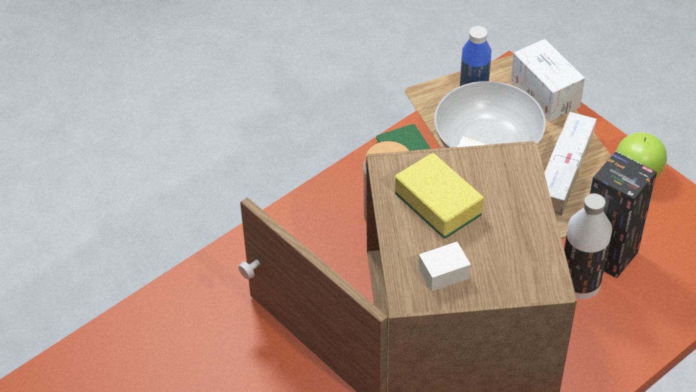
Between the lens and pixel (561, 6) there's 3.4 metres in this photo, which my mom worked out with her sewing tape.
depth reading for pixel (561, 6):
3.4 metres
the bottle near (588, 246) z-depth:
1.74 metres
